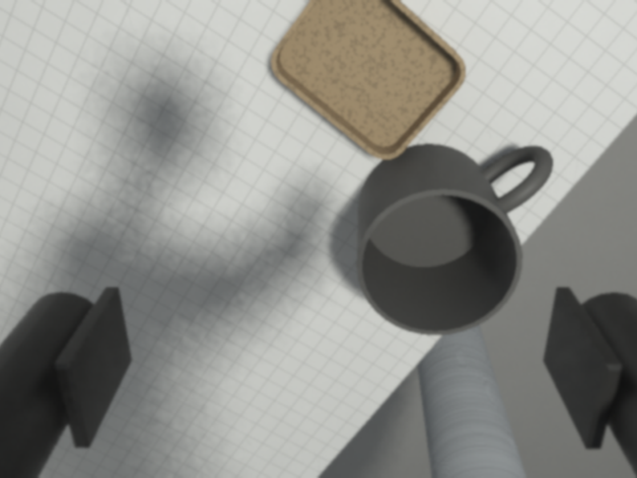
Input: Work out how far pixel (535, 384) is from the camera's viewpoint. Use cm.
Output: Roughly 138.7 centimeters.
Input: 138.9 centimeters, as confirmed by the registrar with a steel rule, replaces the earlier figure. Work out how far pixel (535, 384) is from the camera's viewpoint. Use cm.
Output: 138.9 centimeters.
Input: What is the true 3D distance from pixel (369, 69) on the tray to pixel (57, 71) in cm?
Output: Roughly 19.2 centimeters.
